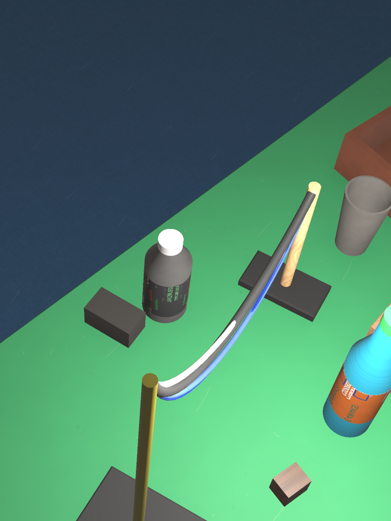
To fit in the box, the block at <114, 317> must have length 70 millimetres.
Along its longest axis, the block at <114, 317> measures 75 millimetres.
